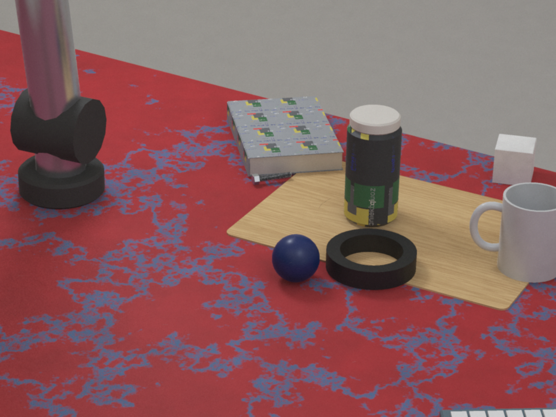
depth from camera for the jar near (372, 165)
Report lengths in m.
~1.99 meters
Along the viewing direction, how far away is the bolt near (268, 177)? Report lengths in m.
~2.14 meters
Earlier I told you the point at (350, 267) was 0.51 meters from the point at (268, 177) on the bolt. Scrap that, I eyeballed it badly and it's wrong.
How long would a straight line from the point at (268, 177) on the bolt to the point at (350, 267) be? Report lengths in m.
~0.28 meters
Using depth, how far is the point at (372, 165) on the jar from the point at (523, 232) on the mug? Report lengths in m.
~0.21 meters
